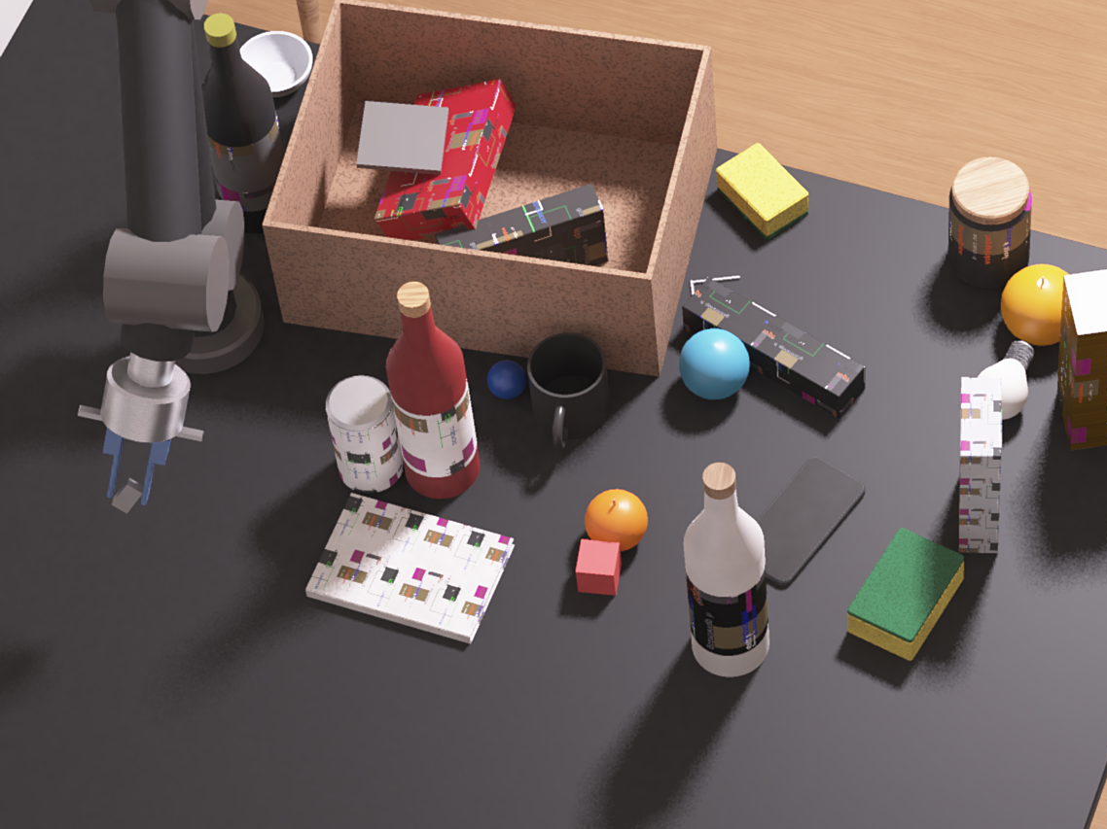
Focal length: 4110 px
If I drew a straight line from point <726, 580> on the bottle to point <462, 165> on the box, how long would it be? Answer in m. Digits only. 0.61
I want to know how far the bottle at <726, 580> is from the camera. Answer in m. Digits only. 3.86
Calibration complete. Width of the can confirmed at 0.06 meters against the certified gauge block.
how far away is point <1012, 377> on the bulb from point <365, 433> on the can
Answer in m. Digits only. 0.61
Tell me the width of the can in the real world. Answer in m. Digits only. 0.06
